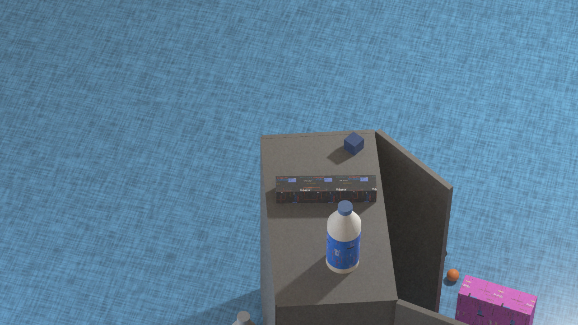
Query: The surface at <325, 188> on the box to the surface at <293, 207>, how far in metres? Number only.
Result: 0.08
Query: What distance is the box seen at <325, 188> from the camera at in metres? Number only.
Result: 4.19
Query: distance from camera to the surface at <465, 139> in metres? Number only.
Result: 5.07
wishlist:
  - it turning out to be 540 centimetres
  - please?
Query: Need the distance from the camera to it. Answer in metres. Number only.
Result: 5.07
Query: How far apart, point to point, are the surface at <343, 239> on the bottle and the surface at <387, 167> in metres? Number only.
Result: 0.42
